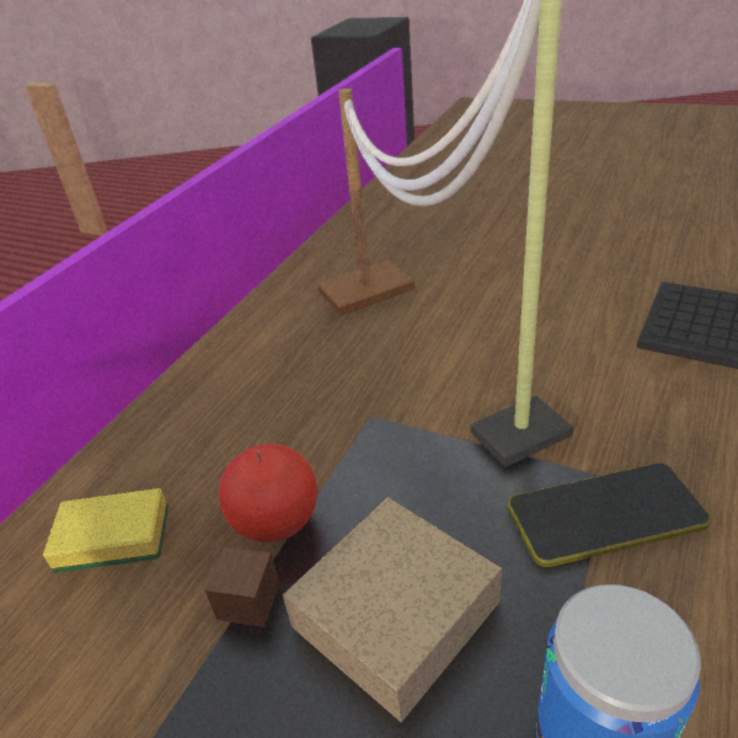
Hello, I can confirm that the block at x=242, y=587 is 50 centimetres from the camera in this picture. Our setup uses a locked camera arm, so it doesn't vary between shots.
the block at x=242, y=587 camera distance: 50 centimetres
